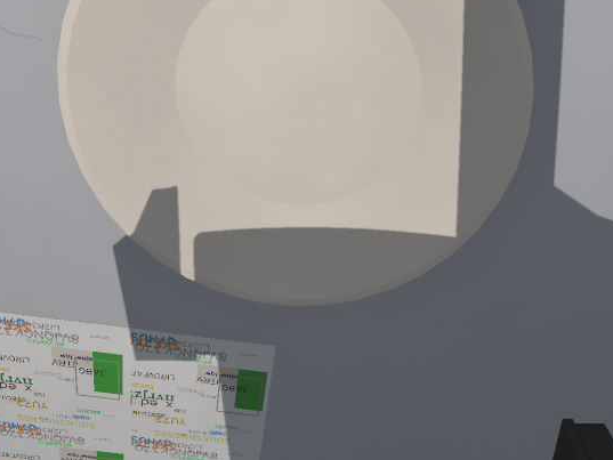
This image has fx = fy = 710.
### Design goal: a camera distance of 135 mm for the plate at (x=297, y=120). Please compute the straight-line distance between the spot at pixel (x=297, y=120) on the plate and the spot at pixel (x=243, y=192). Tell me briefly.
35 mm or so.

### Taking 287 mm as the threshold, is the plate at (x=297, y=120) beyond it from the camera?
No

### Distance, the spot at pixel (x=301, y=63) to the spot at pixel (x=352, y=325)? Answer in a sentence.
The distance is about 117 mm.

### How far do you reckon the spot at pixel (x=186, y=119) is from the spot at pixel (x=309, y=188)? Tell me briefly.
51 mm

